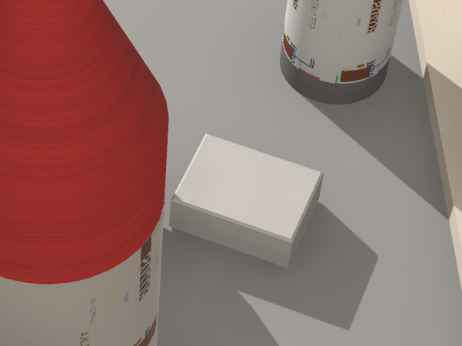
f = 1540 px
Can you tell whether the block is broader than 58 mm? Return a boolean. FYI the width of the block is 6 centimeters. True
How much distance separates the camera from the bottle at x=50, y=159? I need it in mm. 464 mm.
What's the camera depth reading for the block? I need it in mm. 695 mm.
